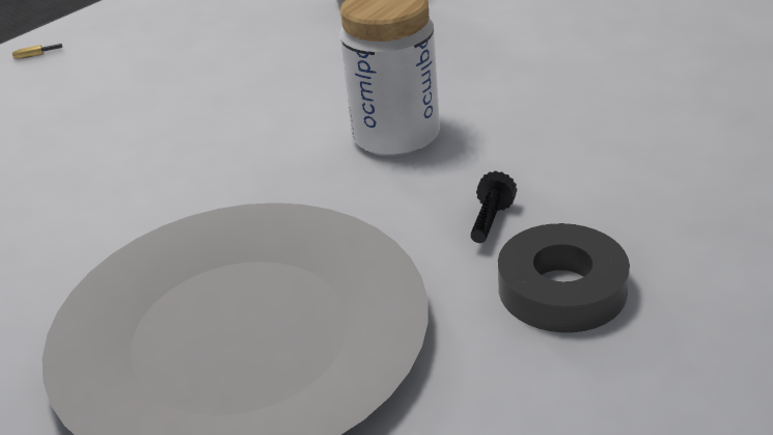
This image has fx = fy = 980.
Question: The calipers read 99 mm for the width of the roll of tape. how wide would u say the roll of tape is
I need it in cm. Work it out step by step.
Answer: Real size = 9.9 cm (from the question)
So the width is 9.9 cm.
